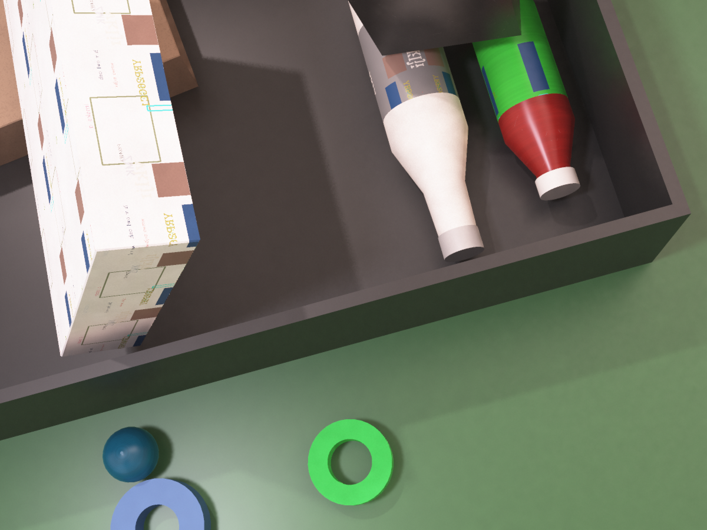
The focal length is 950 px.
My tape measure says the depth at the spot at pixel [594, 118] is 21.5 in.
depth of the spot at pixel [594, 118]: 21.5 in
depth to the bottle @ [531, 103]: 20.5 in
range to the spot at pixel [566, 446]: 20.3 in
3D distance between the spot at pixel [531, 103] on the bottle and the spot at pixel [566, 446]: 7.4 in
